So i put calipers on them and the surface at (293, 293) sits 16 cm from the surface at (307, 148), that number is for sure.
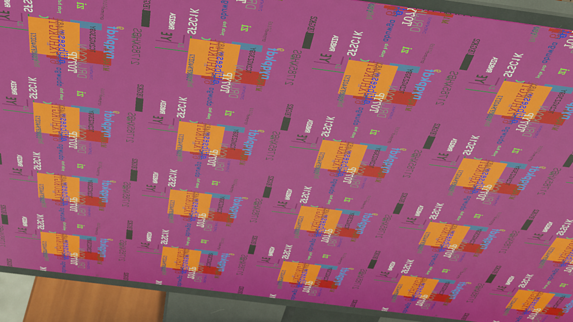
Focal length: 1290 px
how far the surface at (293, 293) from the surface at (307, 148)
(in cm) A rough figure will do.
16 cm
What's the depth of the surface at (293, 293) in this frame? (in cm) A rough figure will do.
72 cm
